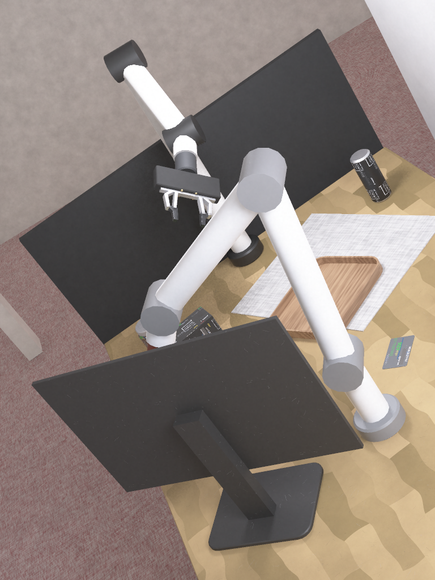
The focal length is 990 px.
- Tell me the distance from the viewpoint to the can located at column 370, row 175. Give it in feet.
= 7.9
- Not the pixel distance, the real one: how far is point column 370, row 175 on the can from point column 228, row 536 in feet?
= 3.3
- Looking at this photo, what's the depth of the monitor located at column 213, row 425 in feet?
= 5.6
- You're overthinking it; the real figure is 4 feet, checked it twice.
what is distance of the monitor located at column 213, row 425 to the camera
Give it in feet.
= 4
